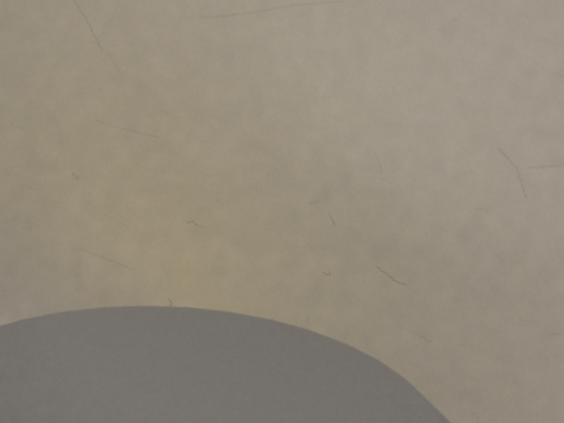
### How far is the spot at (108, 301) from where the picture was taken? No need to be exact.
Close to 0.31 m.

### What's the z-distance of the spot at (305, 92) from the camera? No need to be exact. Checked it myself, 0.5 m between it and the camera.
0.5 m from the camera.

